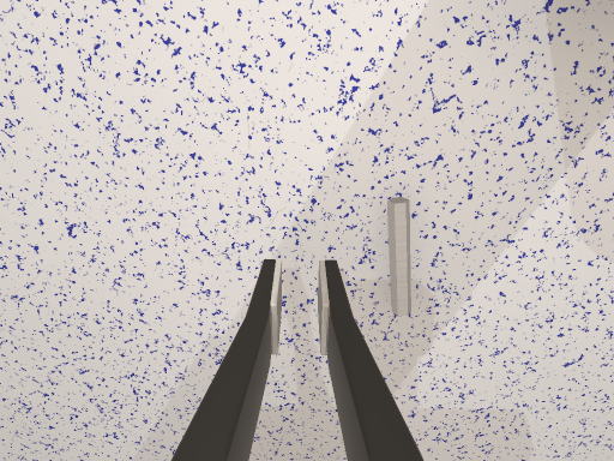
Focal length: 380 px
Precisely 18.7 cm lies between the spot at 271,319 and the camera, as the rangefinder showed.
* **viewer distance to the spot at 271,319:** 18.7 cm
